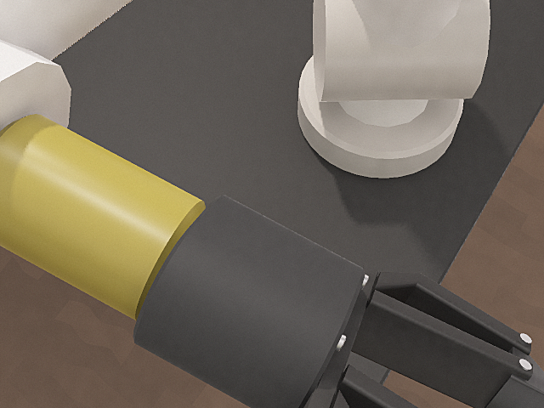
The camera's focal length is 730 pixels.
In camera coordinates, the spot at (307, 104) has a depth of 59 cm.
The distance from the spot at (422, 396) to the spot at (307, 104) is 101 cm.
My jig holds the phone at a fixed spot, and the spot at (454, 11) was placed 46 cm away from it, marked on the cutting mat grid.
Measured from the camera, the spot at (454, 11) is 46 cm away.
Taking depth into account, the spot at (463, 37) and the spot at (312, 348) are 33 cm apart.
